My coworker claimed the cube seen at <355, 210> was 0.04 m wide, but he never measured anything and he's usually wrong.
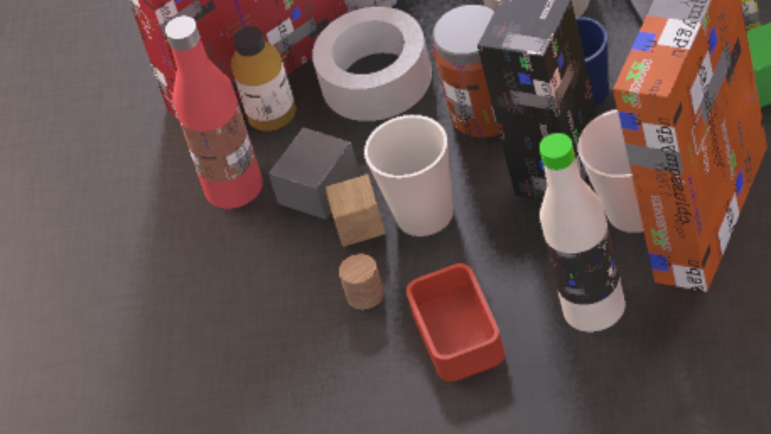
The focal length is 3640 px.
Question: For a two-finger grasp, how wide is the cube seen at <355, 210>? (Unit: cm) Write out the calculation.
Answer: Distance from the camera ≈ 355.9 cm
Endpoints: (335, 216), (375, 204)
Span in pixels = sqrt((375 - 335)^2 + (216 - 204)^2) = 42 px
Physical span = distance from the camera * span in pixels / focal length = 355.9 * 42 / 3640 = 4.1 cm
